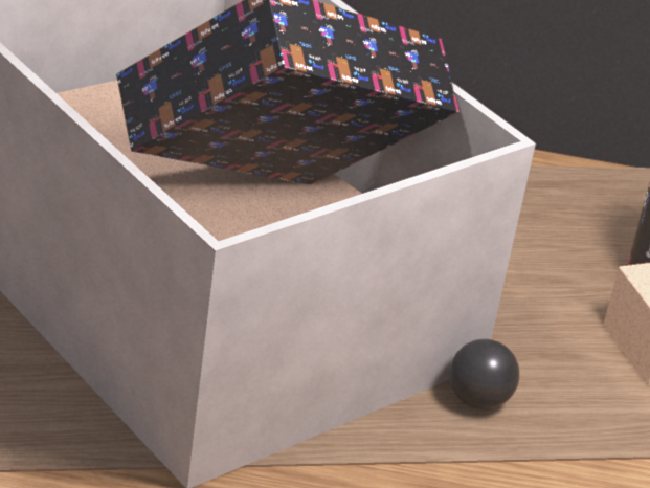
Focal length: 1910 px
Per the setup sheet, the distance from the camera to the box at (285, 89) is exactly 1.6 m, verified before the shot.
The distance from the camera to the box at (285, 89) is 1.6 m.
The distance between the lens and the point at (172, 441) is 1.64 m.
